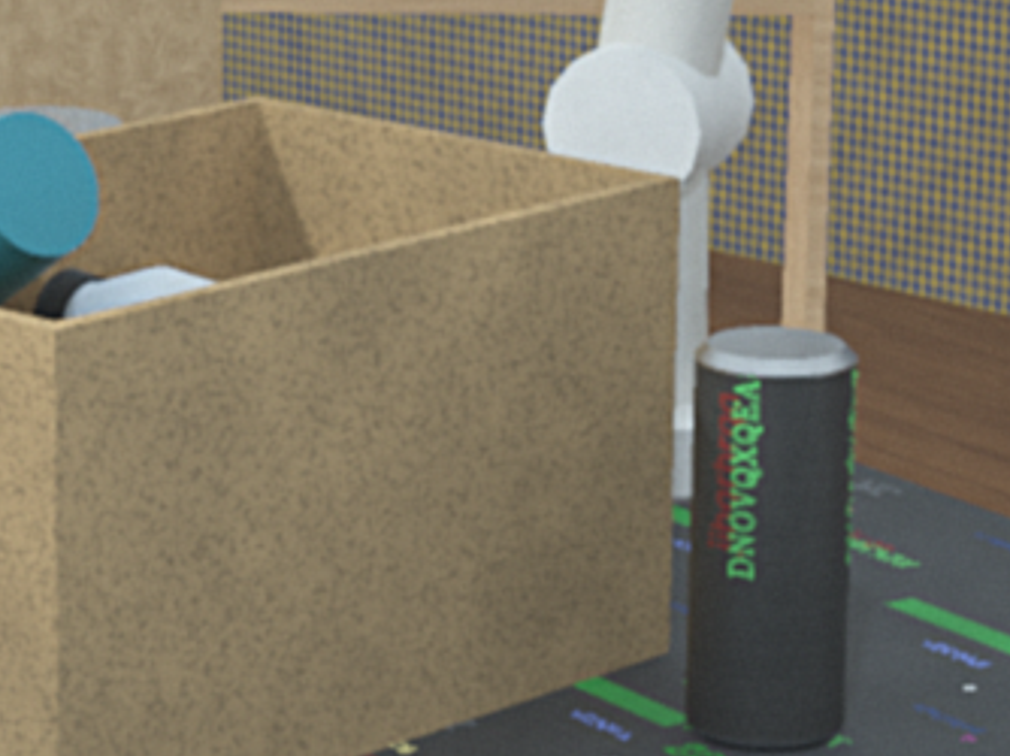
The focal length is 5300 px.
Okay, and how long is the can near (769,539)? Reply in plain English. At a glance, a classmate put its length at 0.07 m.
I'd put the can near (769,539) at 0.14 m.
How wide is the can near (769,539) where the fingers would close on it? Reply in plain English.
0.05 m
